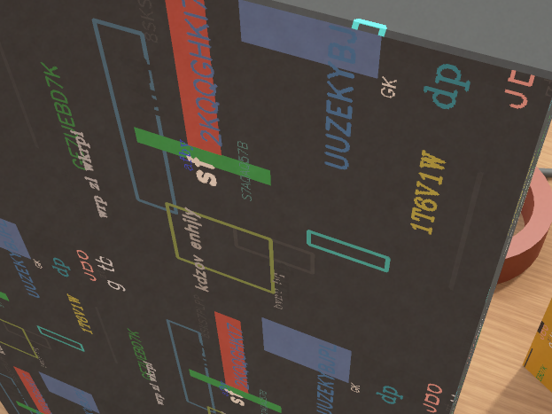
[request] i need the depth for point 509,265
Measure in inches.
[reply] Approximately 17.1 inches
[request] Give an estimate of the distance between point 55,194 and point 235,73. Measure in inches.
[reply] Approximately 3.1 inches
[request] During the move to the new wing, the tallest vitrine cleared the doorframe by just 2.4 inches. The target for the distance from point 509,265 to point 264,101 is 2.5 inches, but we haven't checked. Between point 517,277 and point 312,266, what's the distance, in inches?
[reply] Approximately 12 inches
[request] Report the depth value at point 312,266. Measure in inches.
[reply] Approximately 6.8 inches
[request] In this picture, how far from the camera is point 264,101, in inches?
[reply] Approximately 5.7 inches
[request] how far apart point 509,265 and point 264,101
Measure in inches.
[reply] Approximately 12.7 inches
